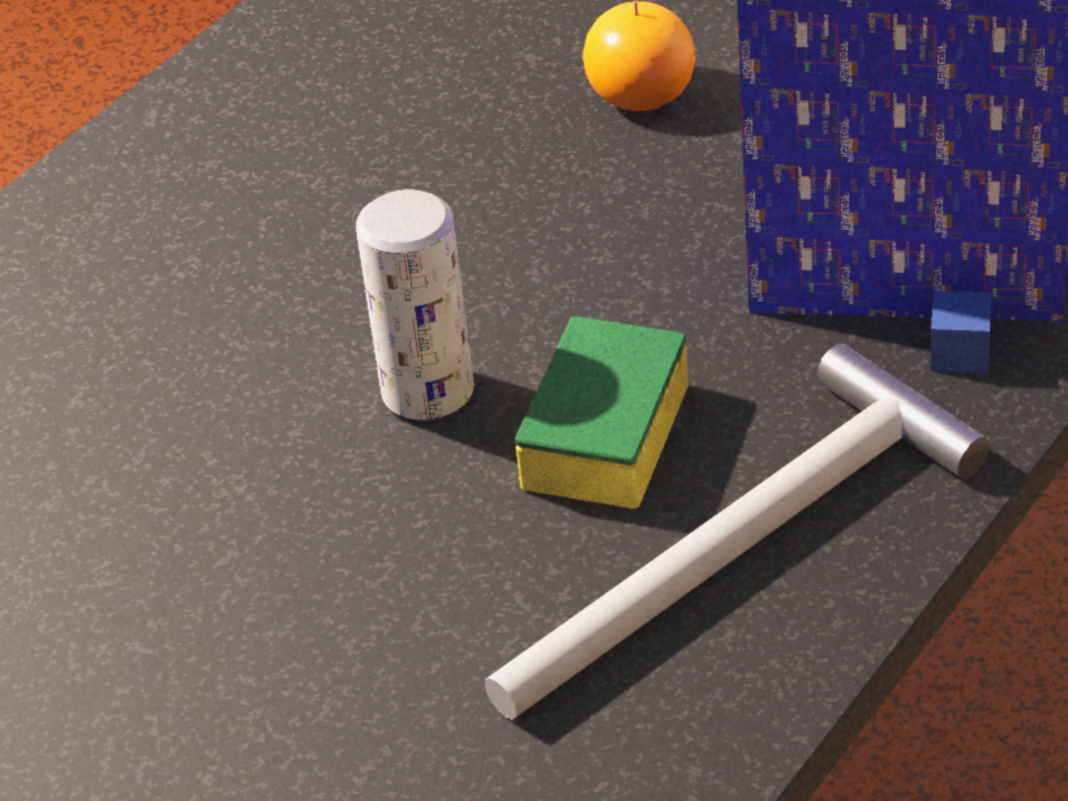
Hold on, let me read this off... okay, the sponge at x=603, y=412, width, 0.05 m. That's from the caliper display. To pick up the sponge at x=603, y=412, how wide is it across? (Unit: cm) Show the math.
True span ≈ 5.0 cm (as stated)
No estimate is needed, so the answer is 5.0 cm.
